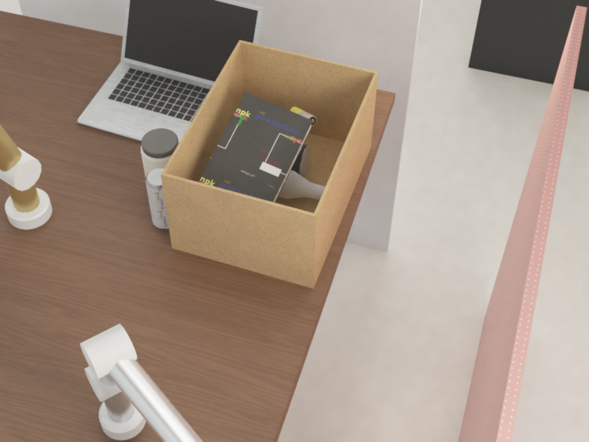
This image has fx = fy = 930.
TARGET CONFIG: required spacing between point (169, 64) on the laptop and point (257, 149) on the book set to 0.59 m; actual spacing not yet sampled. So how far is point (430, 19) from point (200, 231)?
2.08 m
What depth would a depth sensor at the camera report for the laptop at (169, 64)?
2.18 m
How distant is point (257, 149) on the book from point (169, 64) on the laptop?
0.47 m
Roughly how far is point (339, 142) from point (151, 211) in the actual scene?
0.45 m
